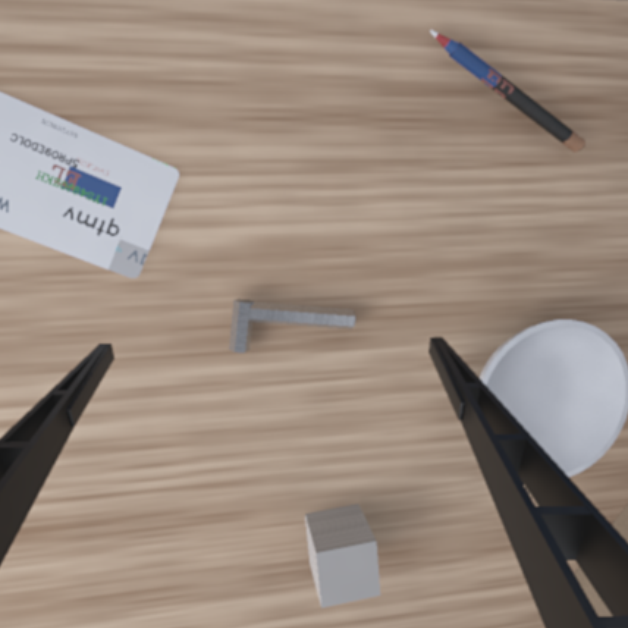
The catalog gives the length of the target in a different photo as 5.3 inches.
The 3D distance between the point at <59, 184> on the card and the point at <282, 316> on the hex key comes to 4.5 inches.
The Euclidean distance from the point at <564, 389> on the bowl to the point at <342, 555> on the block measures 5.7 inches.
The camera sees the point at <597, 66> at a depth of 9.3 inches.
